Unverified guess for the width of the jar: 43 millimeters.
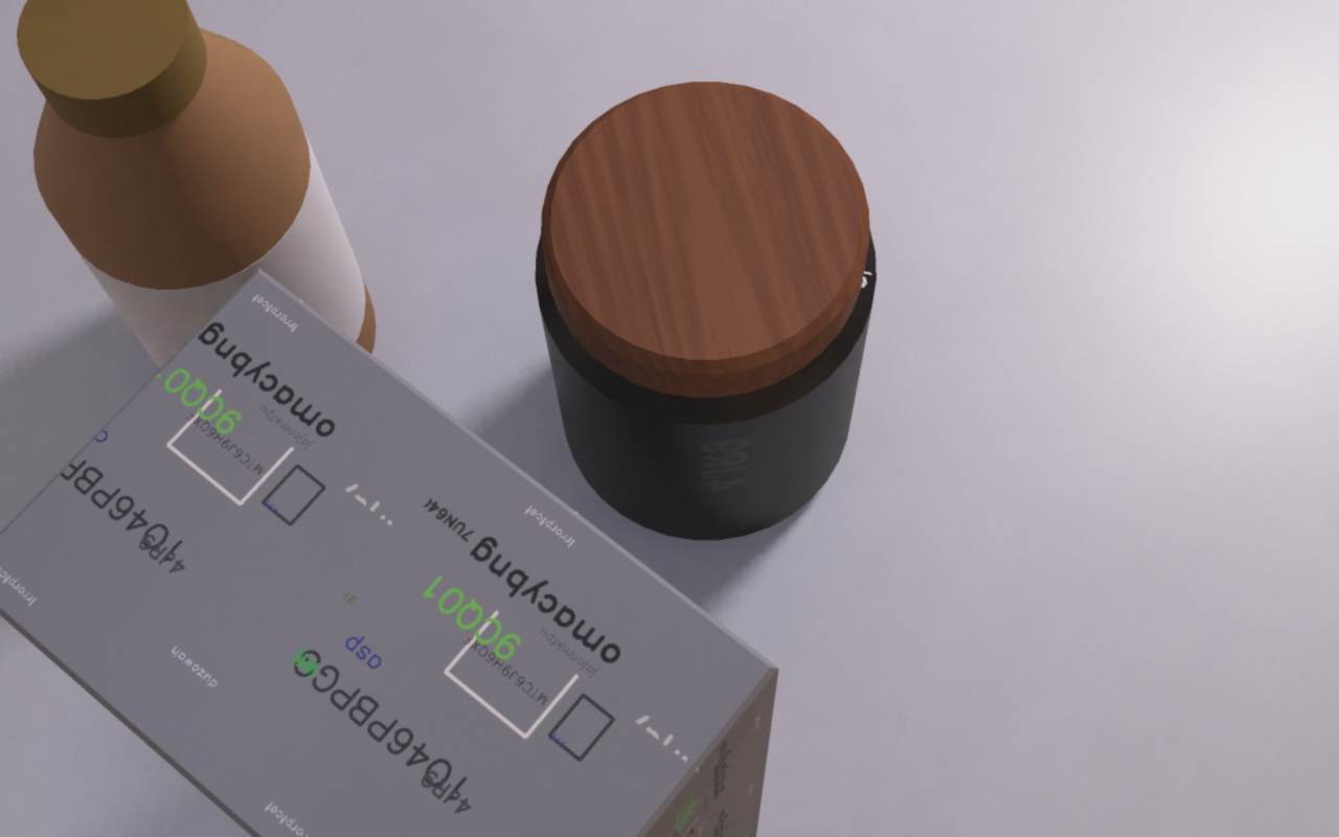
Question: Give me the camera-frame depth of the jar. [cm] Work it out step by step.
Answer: Actual size ≈ 6.5 cm
Edge pixels: (545, 335), (875, 284)
Size in pixels = √((875 - 545)² + (335 - 284)²) = 334 px
Focal length ≈ 1850 px
Distance = focal length × actual size / size in pixels = 1850 × 6.5 / 334 = 36.0 cm
